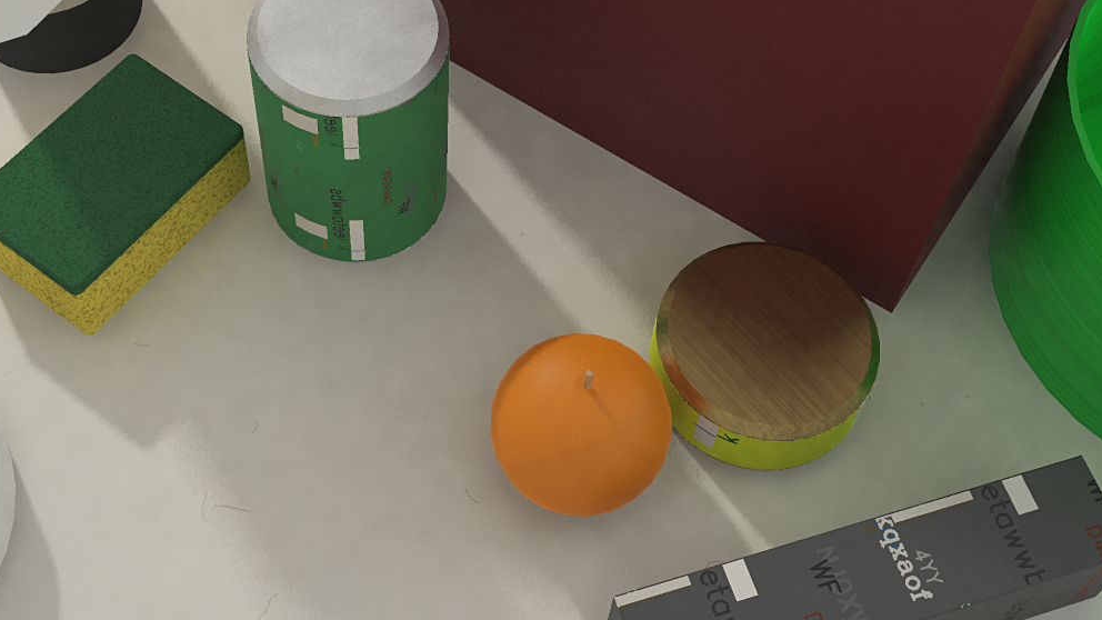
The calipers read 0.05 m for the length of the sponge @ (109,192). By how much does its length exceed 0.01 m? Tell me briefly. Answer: That would be 0.04 m.
